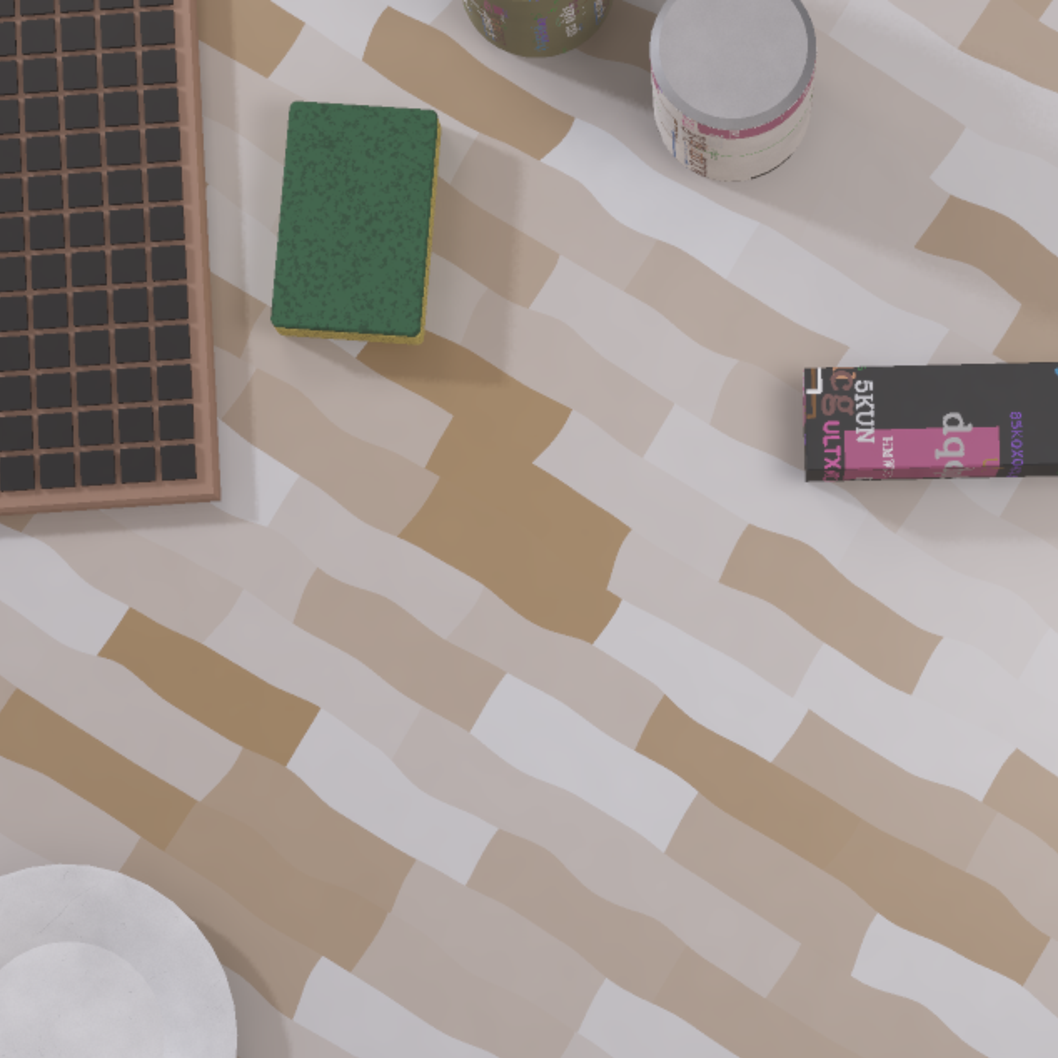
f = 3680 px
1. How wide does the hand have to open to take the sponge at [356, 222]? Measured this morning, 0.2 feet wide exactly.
From what you told me, 0.2 feet.
